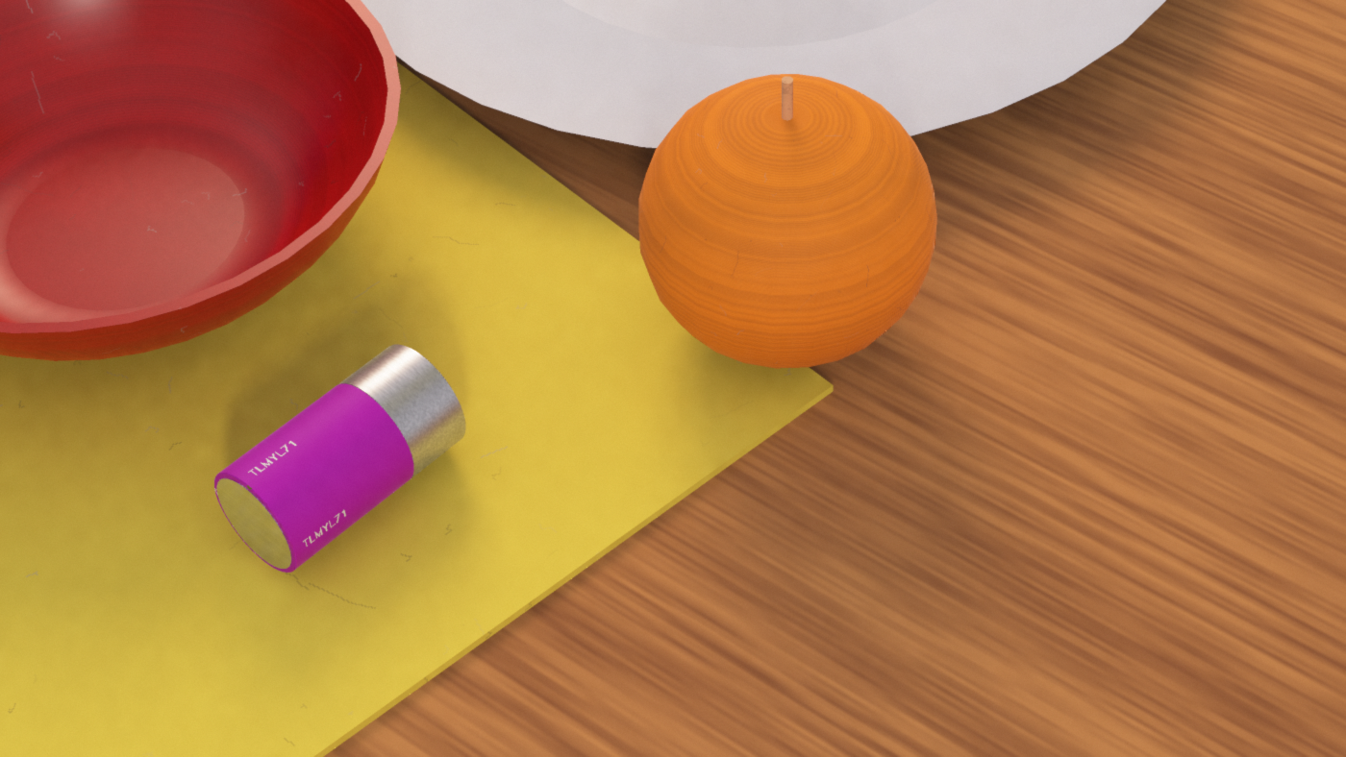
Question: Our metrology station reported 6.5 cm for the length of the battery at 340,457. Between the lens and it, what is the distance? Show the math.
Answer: True size = 6.5 cm (as stated)
Opposite edges: (238, 535), (445, 380)
Size in the image = √((445 − 238)² + (535 − 380)²) = 259 px
Focal length ≈ 2370 px
Depth = focal length × true size ÷ size in the image = 2370 × 6.5 ÷ 259 = 59.5 cm
